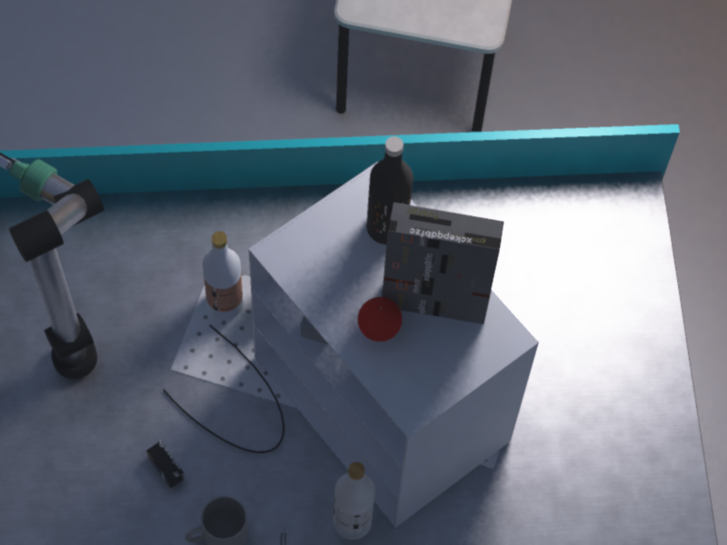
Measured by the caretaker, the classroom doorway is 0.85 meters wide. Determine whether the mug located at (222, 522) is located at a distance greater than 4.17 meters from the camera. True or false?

false

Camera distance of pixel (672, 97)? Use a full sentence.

In camera coordinates, pixel (672, 97) has a depth of 5.12 meters.

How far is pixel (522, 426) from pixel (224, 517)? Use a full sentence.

From pixel (522, 426) to pixel (224, 517) it is 0.63 meters.

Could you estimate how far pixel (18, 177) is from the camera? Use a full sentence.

Pixel (18, 177) sits 3.51 meters from the camera.

